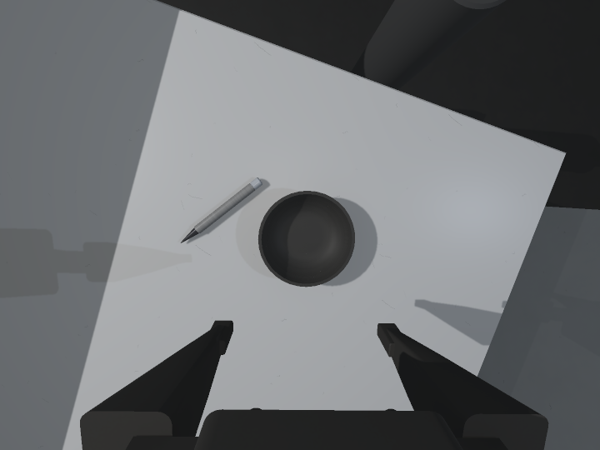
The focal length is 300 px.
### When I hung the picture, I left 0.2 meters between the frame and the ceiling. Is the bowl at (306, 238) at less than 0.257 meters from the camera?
nope

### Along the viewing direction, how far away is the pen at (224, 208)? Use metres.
0.29 meters

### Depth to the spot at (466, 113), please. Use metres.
1.043 meters

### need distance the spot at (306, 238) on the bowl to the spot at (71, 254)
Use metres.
0.229 meters

